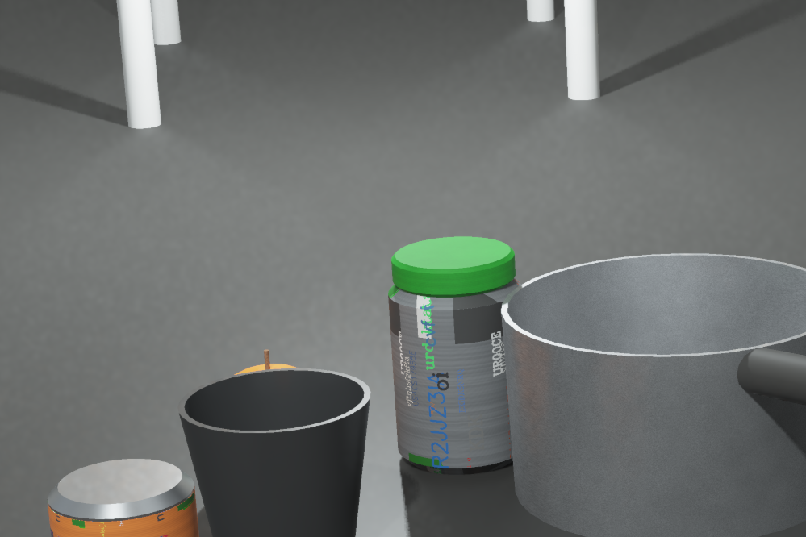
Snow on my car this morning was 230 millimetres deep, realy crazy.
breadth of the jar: 58 millimetres
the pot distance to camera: 1107 millimetres
